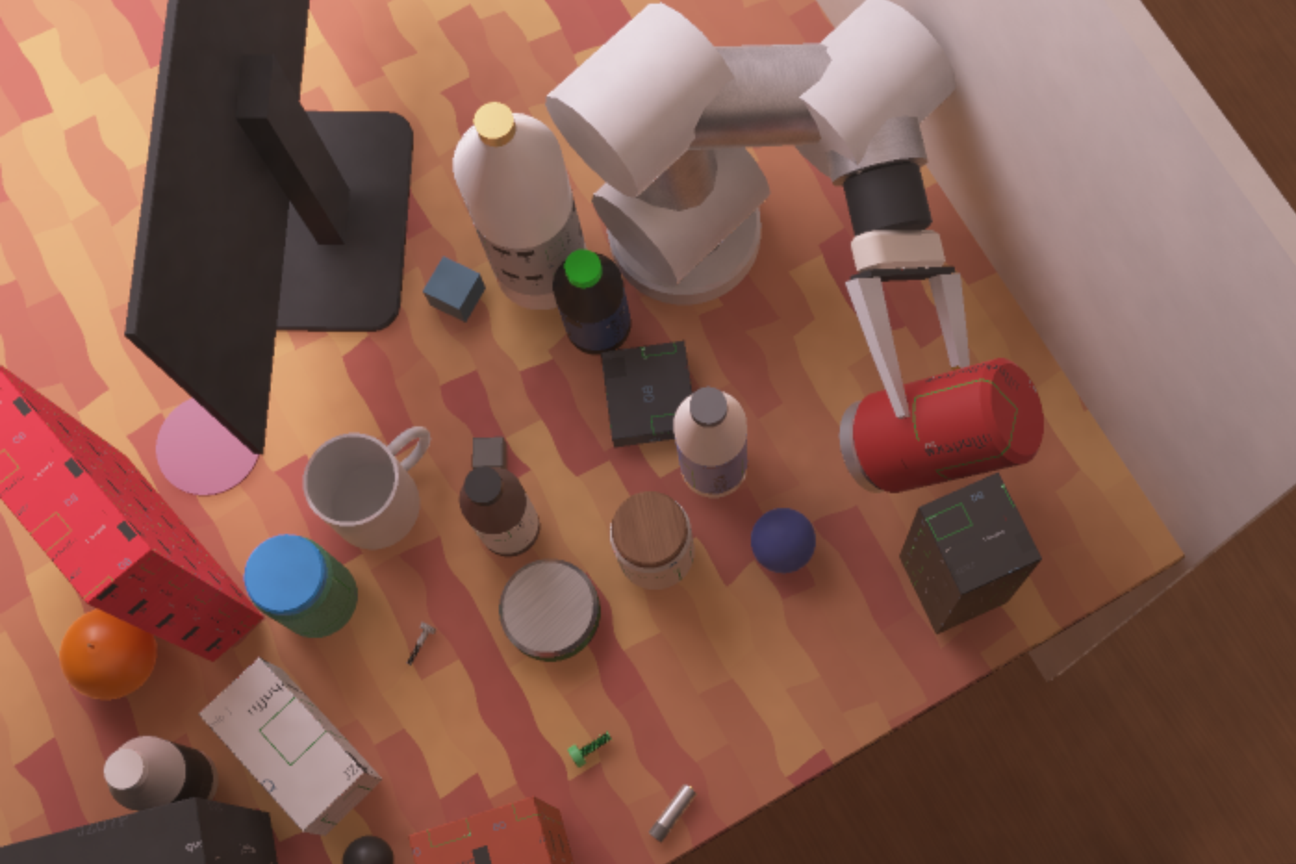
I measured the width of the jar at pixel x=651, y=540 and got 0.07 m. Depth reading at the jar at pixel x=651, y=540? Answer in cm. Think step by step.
Real size = 7.0 cm (from the question)
Edge pixels: (614, 553), (690, 528)
Size in pixels = sqrt((690 - 614)^2 + (553 - 528)^2) = 80 px
Focal length: about 1740 px
Distance from the camera = focal length * real size / size in pixels = 1740 * 7.0 / 80 = 152.2 cm
